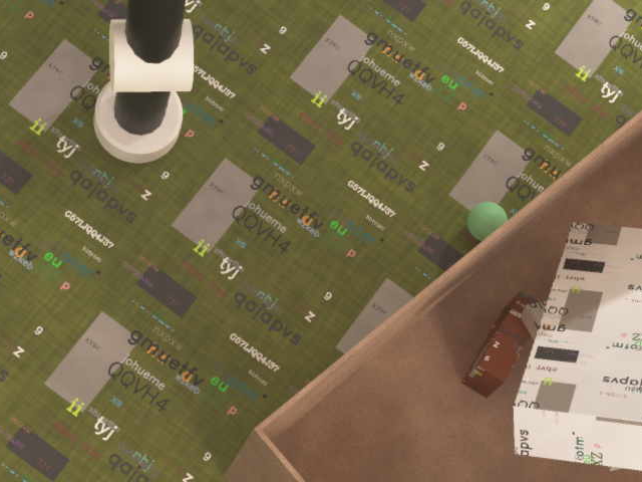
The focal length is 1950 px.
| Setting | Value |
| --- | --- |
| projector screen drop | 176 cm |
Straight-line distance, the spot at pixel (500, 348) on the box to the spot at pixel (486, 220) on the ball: 14 cm.
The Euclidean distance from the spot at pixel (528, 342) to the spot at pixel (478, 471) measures 14 cm.
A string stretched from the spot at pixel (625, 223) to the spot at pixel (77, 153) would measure 56 cm.
